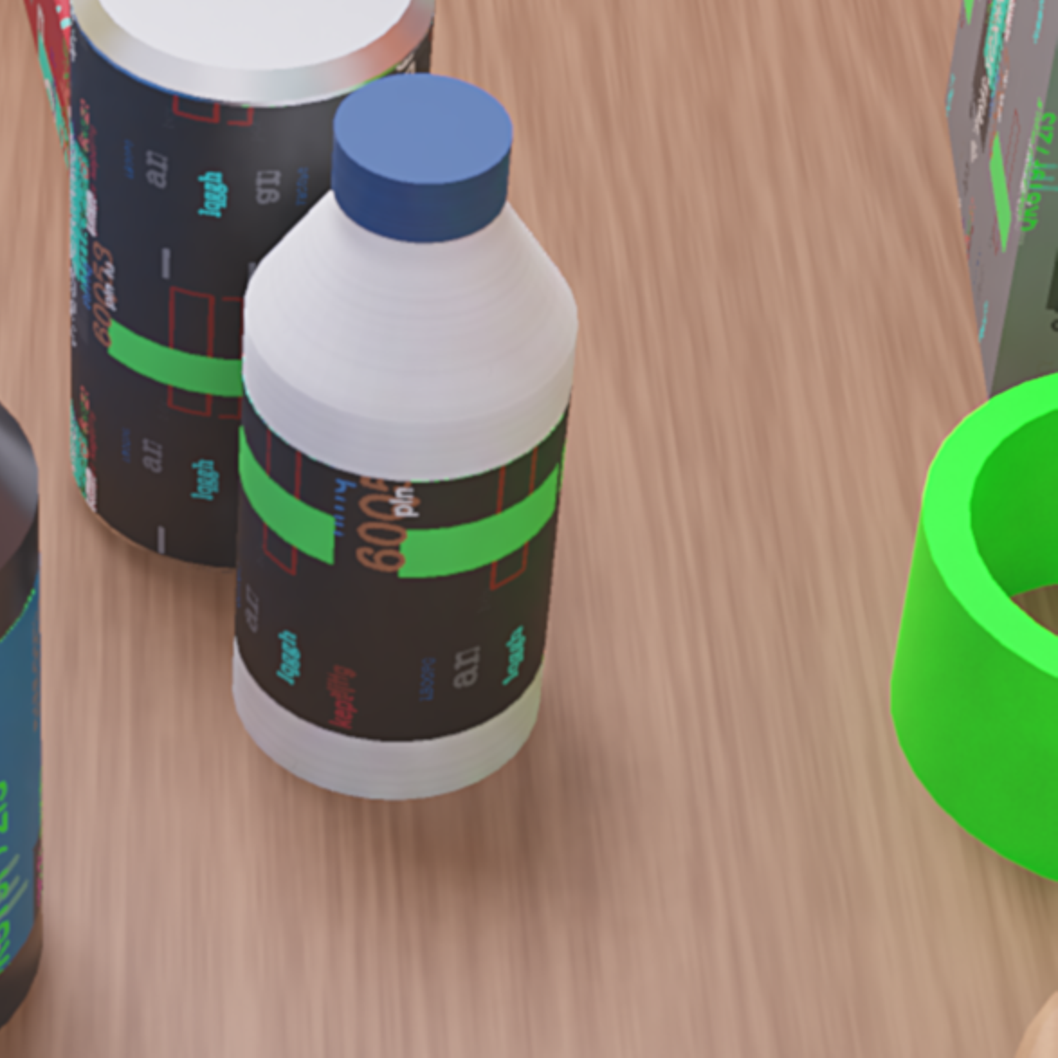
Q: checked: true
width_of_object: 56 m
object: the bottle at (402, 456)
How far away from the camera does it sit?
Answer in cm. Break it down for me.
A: 56 m can't be right, so I'll go by the picture.
Actual size ~ 5.6 cm
Endpoints: (242, 429), (564, 443)
Size in the image = sqrt((564 - 242)**2 + (443 - 429)**2) = 322 px
Focal length ~ 4250 px
Depth = focal length * actual size / size in the image = 4250 * 5.6 / 322 = 73.9 cm
